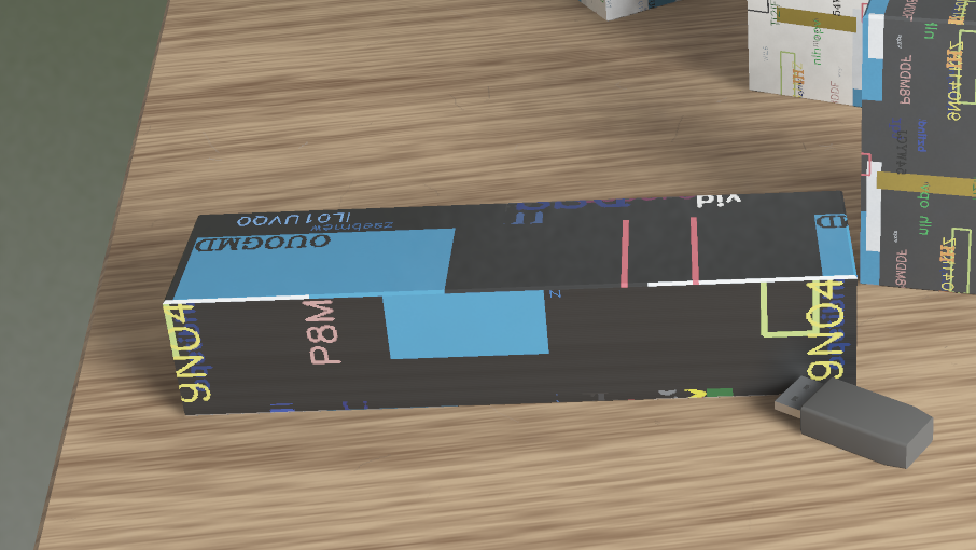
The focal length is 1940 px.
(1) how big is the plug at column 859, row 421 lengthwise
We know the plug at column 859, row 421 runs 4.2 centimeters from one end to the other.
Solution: 4.2 centimeters
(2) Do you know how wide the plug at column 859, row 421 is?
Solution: About 1.8 centimeters
